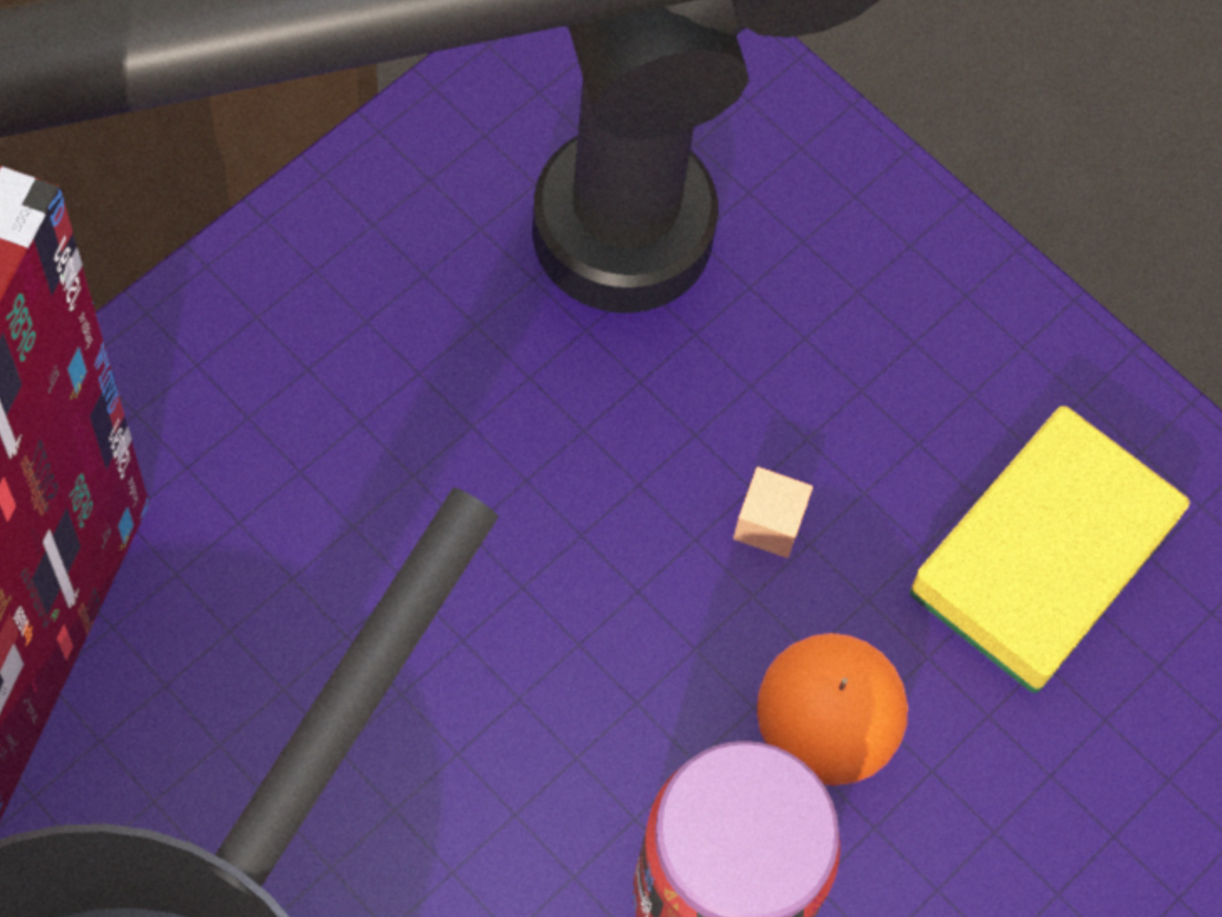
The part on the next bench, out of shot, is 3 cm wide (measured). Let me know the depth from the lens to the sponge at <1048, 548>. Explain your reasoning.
Real size ≈ 7.1 cm
Edge pixels: (985, 494), (1113, 600)
Size in pixels = √((1113 − 985)² + (600 − 494)²) = 166 px
Focal length ≈ 2550 px
Depth = focal length × real size / size in pixels = 2550 × 7.1 / 166 = 109.1 cm
